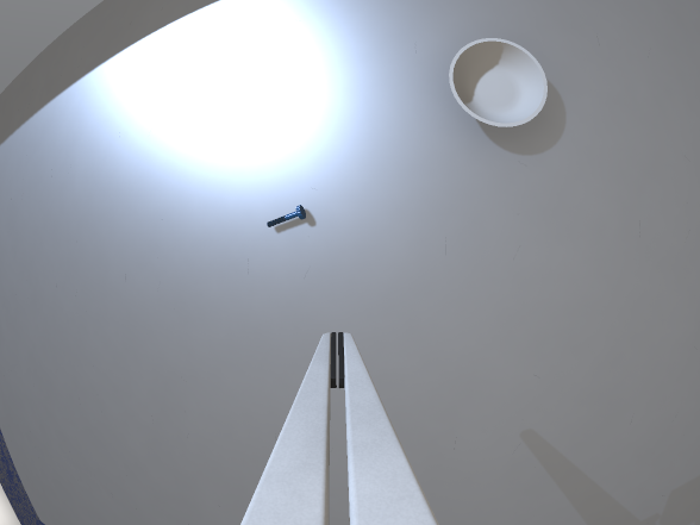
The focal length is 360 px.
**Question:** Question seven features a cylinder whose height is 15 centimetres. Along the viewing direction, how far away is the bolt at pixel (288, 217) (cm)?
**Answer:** 29.4 centimetres.

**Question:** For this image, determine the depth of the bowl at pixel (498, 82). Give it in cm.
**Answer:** 25 centimetres.

